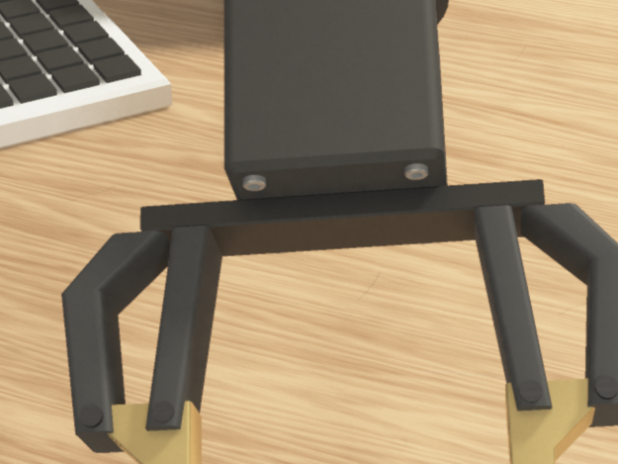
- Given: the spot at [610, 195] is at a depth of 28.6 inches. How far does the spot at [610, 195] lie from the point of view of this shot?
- 28.6 inches
